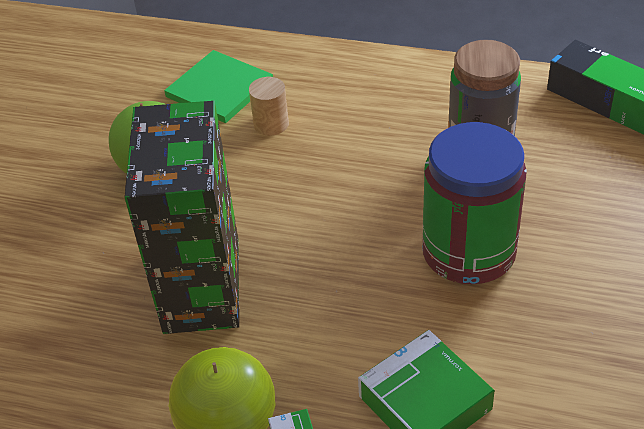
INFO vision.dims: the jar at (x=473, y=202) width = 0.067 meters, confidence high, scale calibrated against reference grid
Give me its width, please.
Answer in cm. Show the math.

Actual span = 6.7 cm, as given
So the width is 6.7 cm.
